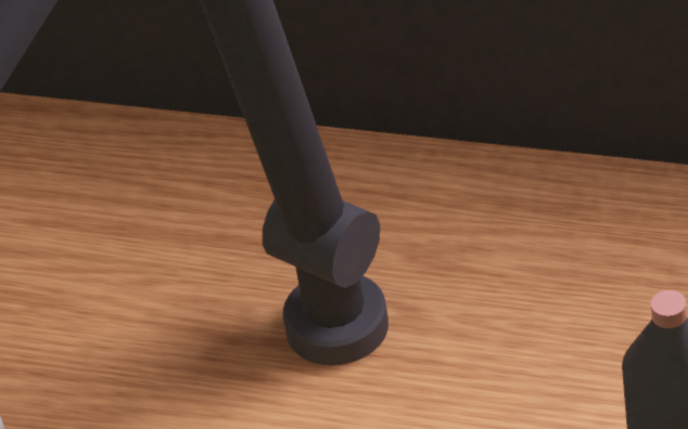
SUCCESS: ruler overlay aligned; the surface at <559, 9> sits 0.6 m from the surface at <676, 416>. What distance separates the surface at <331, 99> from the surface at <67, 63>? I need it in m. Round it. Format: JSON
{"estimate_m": 0.3}

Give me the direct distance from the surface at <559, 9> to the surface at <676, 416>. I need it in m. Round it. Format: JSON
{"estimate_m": 0.6}

